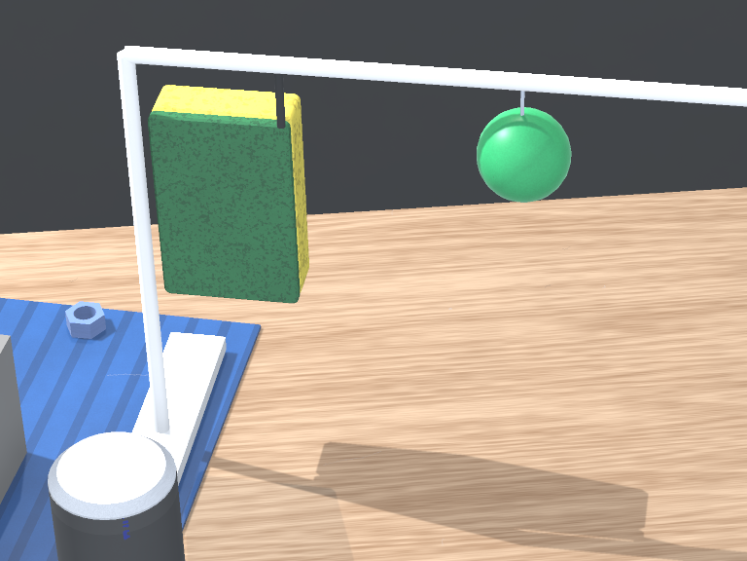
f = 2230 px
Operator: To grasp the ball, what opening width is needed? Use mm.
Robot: Width-wise, the ball comes in at 42 mm.
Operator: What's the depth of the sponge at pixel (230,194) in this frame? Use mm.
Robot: The scene depth at the sponge at pixel (230,194) is 1039 mm.
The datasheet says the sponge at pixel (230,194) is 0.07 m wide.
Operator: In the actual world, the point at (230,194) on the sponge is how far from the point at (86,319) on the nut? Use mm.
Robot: The distance from the point at (230,194) on the sponge to the point at (86,319) on the nut is 203 mm.
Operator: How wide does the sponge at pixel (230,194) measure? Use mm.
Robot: Measured across, the sponge at pixel (230,194) comes to 70 mm.
